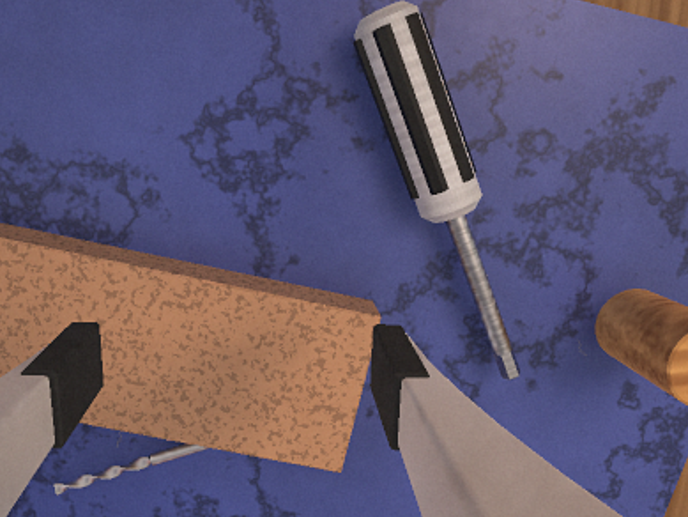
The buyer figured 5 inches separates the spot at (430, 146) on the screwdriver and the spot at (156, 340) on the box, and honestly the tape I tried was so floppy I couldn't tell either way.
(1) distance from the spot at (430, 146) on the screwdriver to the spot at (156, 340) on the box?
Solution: 4.1 inches
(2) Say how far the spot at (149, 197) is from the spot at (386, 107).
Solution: 3.3 inches
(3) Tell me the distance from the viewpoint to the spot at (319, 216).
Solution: 8.3 inches
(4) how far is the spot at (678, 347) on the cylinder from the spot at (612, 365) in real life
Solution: 1.9 inches
